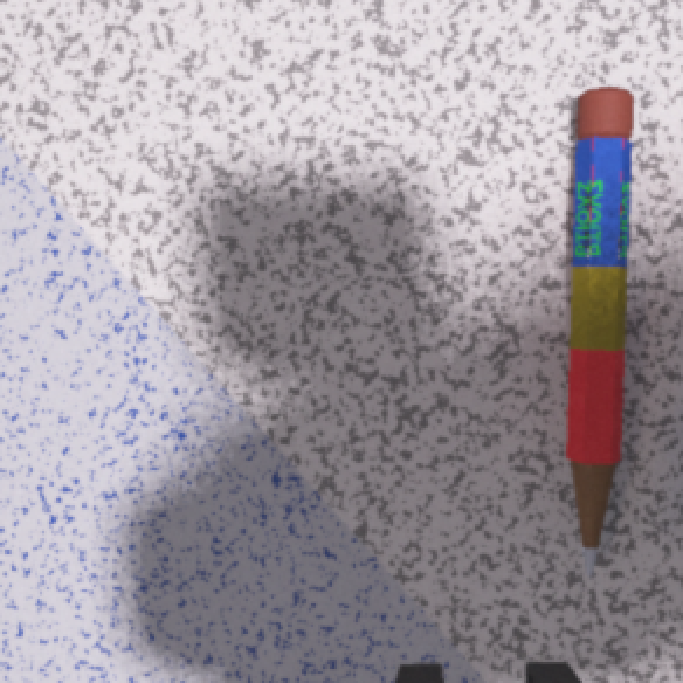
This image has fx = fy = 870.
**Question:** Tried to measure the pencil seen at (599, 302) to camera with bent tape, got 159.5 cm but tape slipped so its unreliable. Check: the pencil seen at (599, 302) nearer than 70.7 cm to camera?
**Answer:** Yes.

